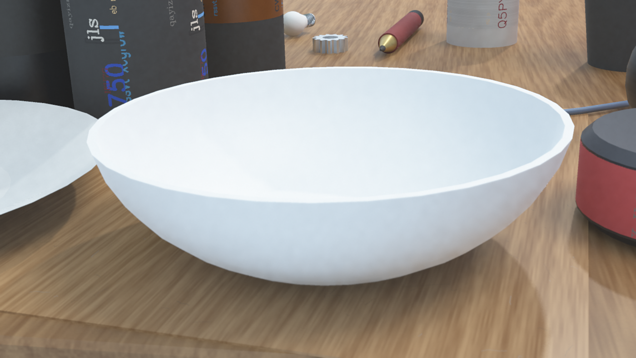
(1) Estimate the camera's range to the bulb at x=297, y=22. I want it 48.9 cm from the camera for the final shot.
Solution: 72.2 cm from the camera.
